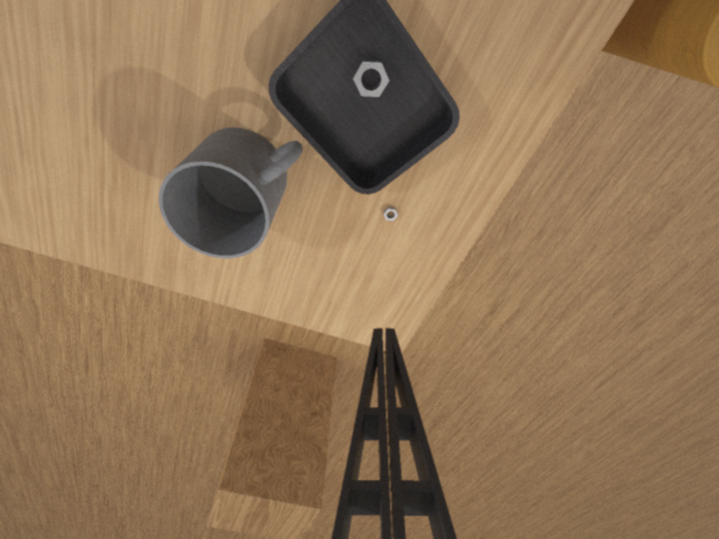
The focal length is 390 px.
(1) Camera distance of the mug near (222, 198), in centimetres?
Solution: 40.2 centimetres
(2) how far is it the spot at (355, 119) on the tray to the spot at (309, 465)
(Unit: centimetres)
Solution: 126.9 centimetres
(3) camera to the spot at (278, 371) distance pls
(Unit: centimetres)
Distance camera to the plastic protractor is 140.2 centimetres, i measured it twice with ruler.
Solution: 156.7 centimetres
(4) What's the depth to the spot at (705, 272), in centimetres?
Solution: 141.1 centimetres
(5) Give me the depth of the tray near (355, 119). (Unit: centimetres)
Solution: 35.3 centimetres
